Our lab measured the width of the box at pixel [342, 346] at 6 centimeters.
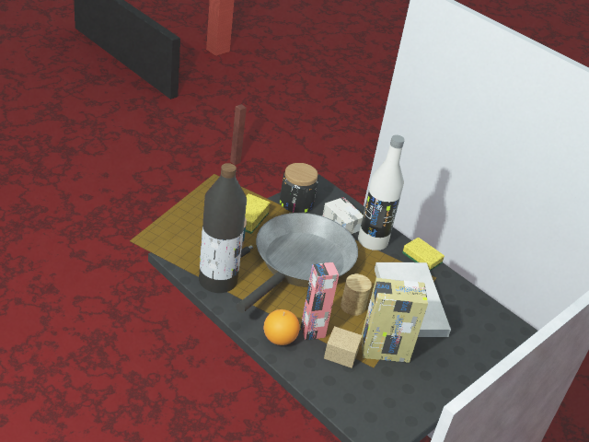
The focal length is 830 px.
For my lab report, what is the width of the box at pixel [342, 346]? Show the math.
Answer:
Actual size = 6.0 cm (as stated)
No estimate is needed, so the answer is 6.0 cm.
